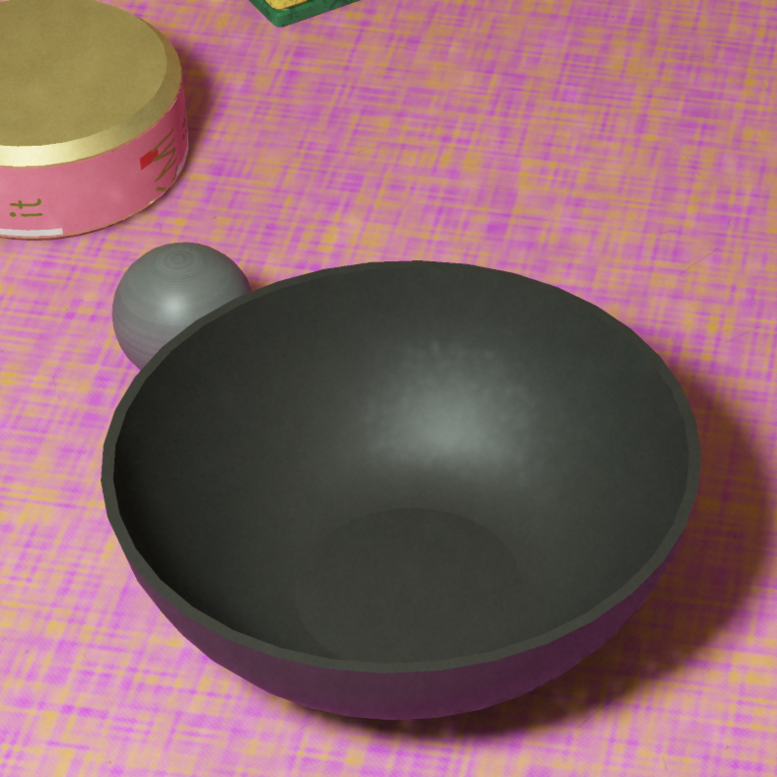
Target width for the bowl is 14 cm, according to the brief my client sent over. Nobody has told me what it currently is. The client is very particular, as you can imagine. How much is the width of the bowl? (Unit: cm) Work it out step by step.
Distance from the camera: about 67.7 cm
Edges: (103, 490), (697, 490)
Span in pixels = 697 - 103 = 594 px
Focal length: about 2770 px
Physical span = distance from the camera * span in pixels / focal length = 67.7 * 594 / 2770 = 14.5 cm
